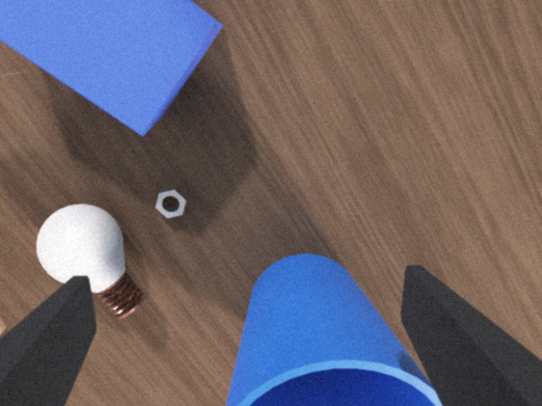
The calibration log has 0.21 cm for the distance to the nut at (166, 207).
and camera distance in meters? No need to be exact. About 0.21m, going by the photo. Is 0.21 cm a typo?
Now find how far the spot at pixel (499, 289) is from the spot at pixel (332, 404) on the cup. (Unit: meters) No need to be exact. 0.11m
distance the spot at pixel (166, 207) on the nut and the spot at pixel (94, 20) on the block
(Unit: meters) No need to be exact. 0.09m
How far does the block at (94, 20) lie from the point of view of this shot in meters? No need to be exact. 0.15m
